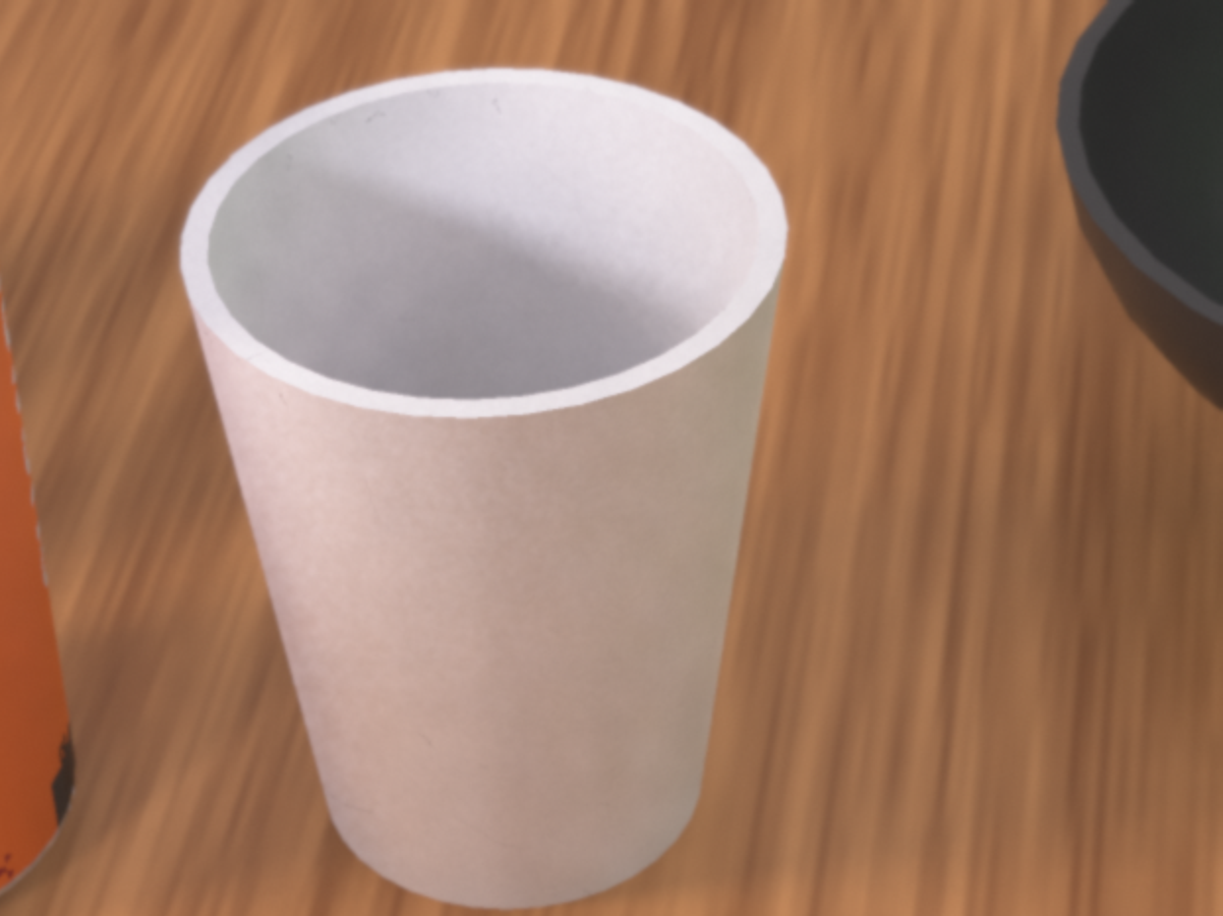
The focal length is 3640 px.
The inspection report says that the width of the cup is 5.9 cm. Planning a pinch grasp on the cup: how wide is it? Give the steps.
Real size = 5.9 cm (your figure)
So the width is 5.9 cm.
